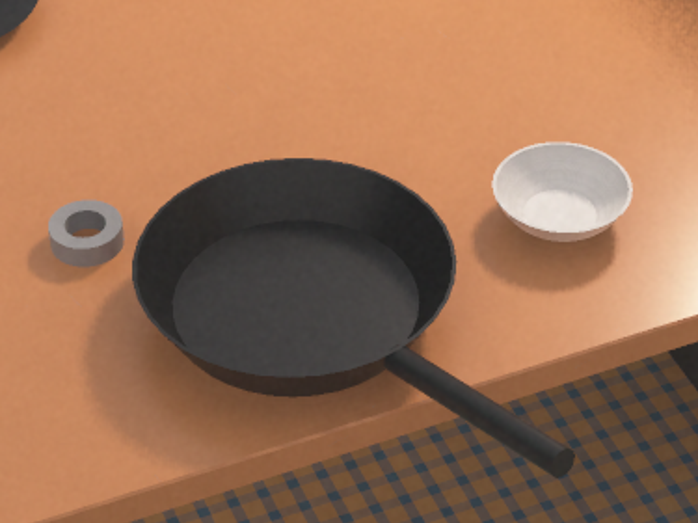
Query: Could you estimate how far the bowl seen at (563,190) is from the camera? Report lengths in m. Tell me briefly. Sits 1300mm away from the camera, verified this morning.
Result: The camera is separated from the bowl seen at (563,190) by 1.3 m.
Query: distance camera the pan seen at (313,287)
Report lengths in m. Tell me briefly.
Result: The camera sees the pan seen at (313,287) at a depth of 1.24 m.
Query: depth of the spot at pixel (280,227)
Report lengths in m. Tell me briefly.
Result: The spot at pixel (280,227) has a depth from the camera of 1.28 m.
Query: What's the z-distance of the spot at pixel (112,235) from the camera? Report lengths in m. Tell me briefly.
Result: Relative to the camera, the spot at pixel (112,235) sits at a depth of 1.25 m.
